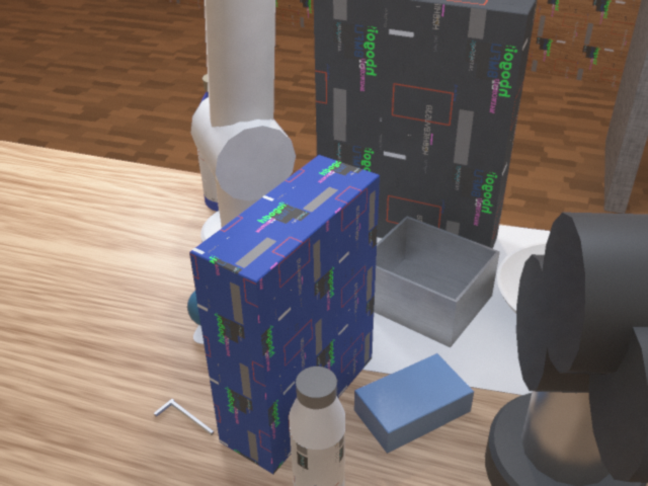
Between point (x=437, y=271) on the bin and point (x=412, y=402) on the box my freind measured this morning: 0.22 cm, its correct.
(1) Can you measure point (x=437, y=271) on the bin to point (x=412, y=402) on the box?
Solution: I think there's been a mix-up: it looks like 0.217 meters, not 0.22 cm.
